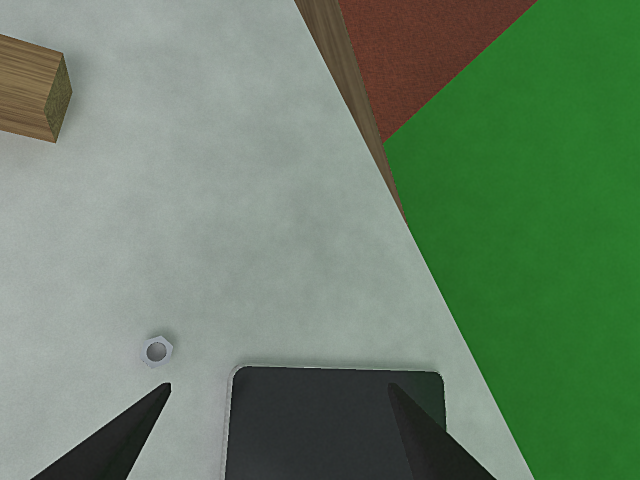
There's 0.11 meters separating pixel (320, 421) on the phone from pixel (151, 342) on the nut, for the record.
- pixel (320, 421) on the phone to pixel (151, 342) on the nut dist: 0.11 meters.
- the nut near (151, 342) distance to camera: 0.23 meters.
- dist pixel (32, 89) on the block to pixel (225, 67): 0.13 meters.
